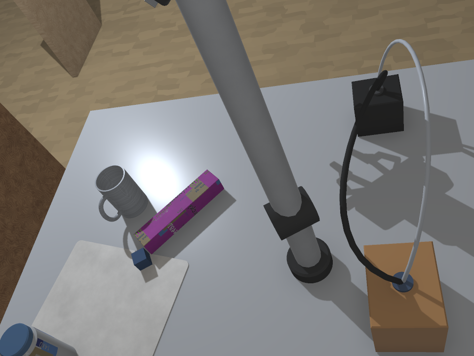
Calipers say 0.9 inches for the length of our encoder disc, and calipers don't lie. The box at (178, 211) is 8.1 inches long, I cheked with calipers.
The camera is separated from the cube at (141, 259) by 35.8 inches.
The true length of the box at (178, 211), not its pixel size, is 8.1 inches.
